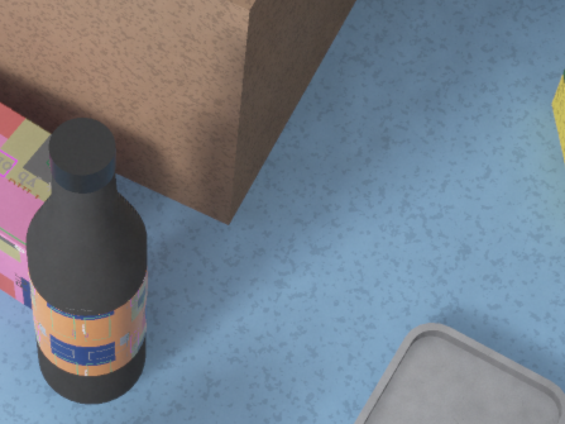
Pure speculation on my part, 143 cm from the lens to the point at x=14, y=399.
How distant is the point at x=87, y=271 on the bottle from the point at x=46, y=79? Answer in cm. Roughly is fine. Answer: 18 cm
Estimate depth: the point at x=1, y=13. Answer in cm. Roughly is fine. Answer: 101 cm
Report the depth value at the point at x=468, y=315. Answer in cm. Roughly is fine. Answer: 108 cm
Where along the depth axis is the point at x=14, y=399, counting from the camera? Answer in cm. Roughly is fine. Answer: 103 cm
